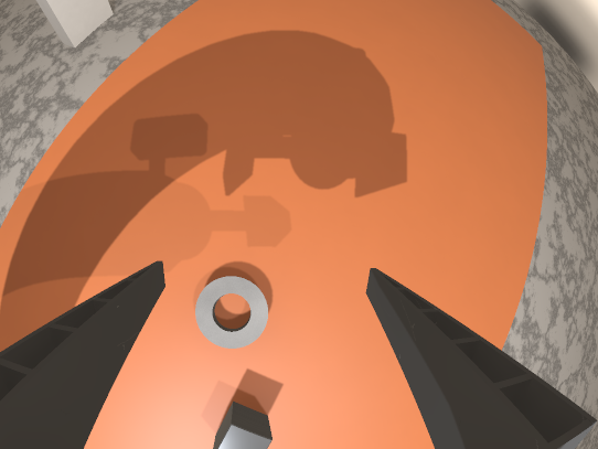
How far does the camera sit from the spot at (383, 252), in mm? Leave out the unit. 284
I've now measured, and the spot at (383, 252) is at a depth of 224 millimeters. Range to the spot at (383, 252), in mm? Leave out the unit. 224
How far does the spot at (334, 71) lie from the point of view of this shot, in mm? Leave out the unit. 257
